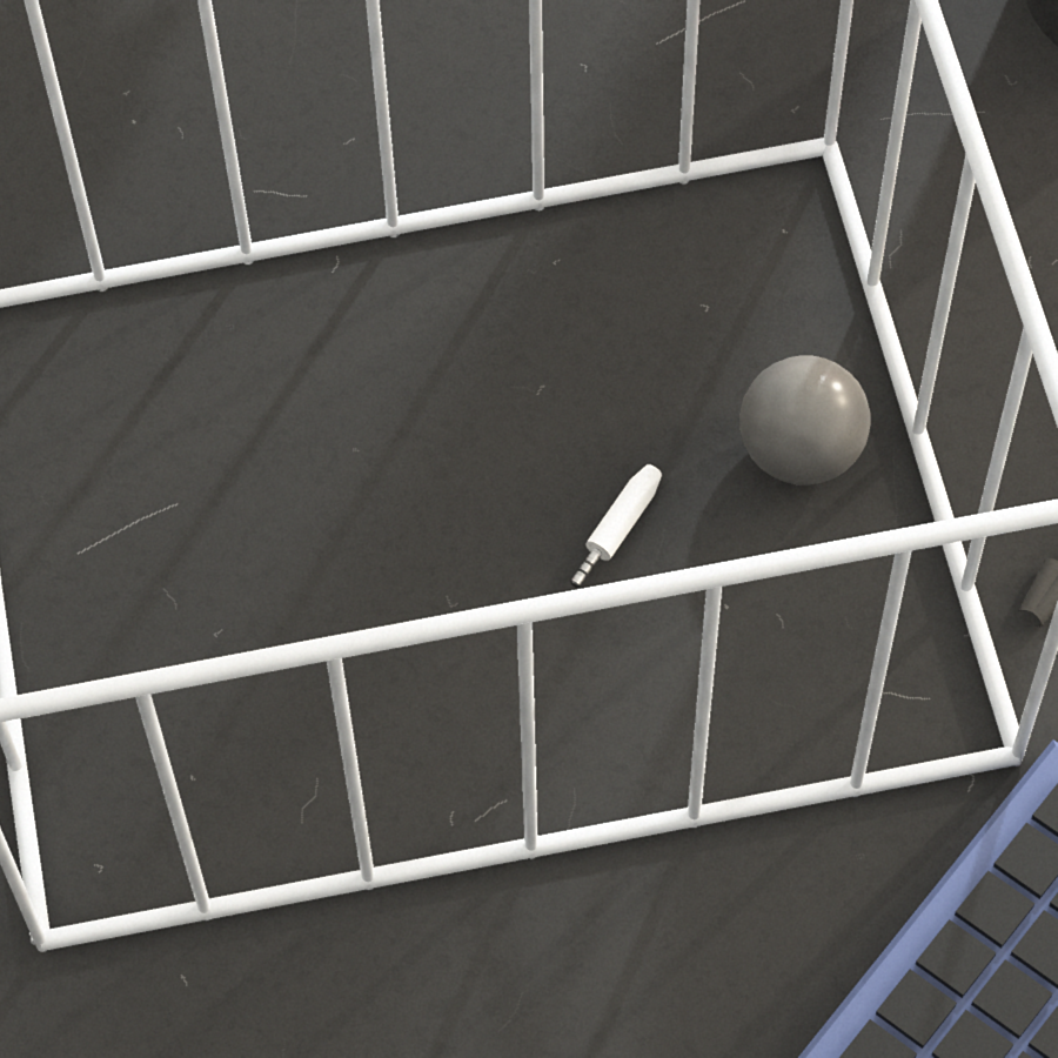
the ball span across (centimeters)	3.9
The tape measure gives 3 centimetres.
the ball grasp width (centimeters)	3
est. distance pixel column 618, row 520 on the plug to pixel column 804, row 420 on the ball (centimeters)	5
